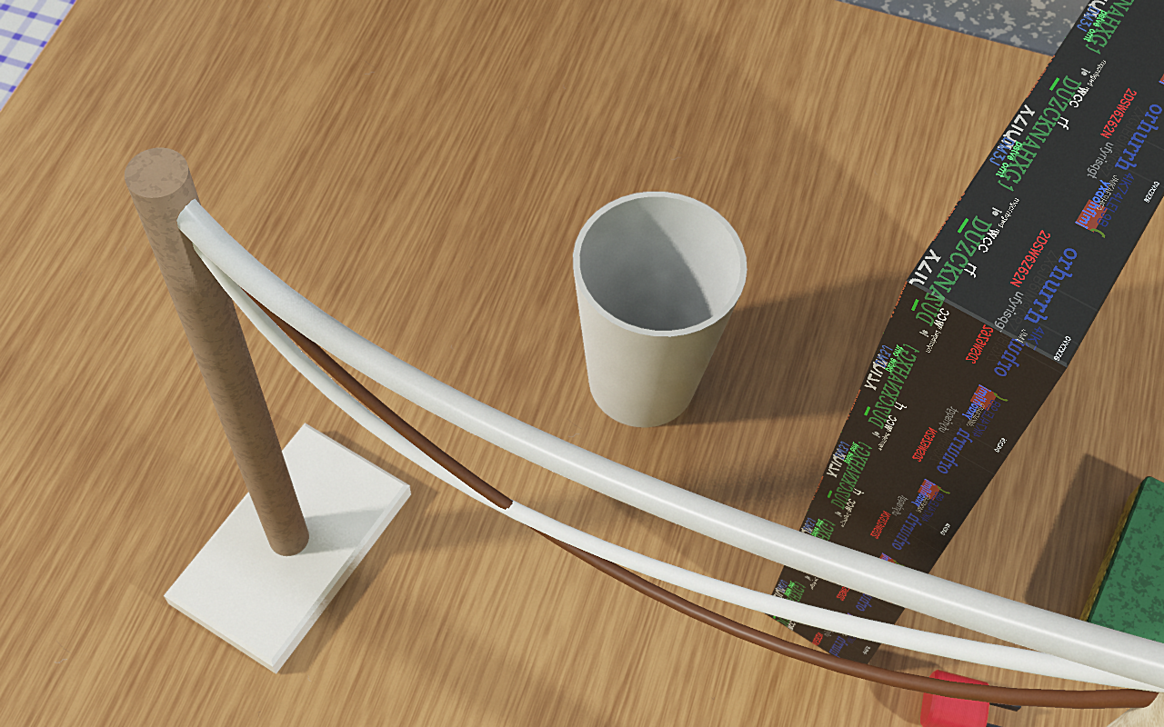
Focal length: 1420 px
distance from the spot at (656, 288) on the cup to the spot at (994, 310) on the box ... 31.8 centimeters
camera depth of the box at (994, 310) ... 43.8 centimeters
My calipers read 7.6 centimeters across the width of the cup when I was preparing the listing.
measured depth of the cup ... 74.7 centimeters
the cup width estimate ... 7.6 centimeters
